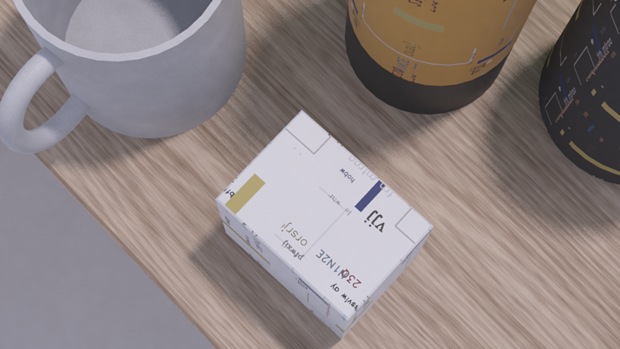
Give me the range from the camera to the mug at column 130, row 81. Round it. ~17 inches
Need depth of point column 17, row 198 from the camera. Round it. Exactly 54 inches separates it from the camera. 54 inches
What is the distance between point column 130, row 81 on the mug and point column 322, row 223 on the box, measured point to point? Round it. ~3 inches
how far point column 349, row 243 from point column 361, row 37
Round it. ~4 inches
